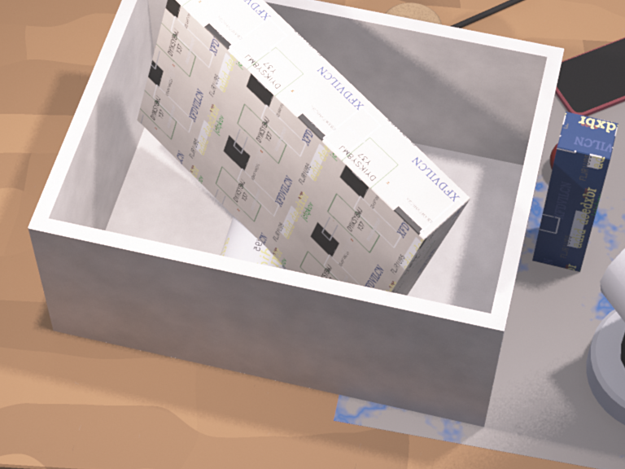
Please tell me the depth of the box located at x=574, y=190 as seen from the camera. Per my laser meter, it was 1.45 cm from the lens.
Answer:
About 1.45 m, going by the photo. Is 1.45 cm a typo?
